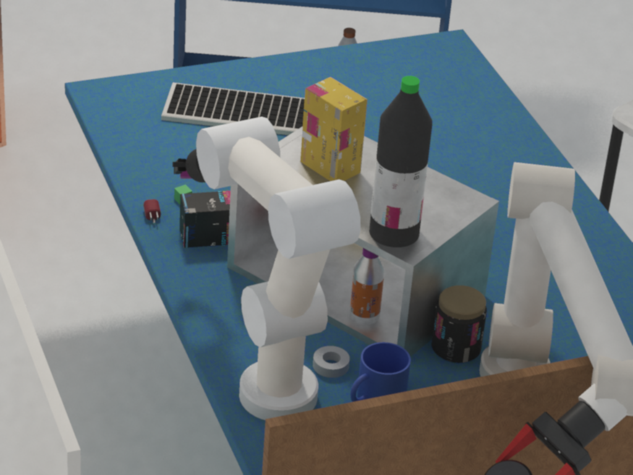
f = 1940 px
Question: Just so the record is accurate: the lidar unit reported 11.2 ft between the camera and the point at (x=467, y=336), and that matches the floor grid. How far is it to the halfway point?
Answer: 5.6 ft

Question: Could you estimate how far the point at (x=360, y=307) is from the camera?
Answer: 11.4 ft

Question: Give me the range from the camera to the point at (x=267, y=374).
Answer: 10.8 ft

